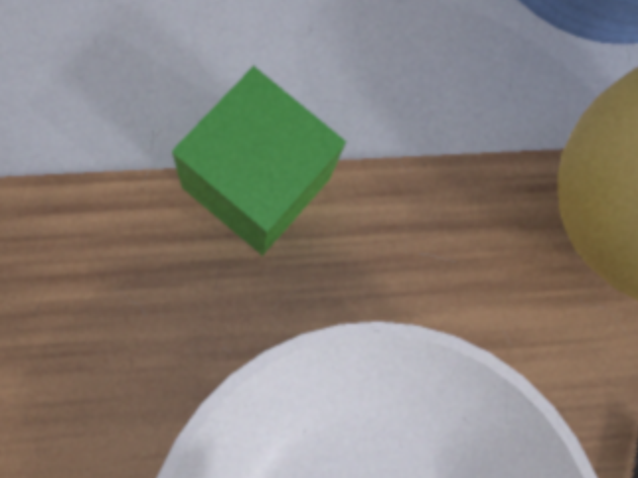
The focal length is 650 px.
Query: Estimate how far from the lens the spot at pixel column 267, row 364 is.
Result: 6 inches
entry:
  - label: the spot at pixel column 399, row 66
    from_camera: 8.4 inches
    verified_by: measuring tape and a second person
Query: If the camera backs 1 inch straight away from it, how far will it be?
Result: 9.4 inches
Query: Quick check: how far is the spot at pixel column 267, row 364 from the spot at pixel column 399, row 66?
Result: 4.3 inches
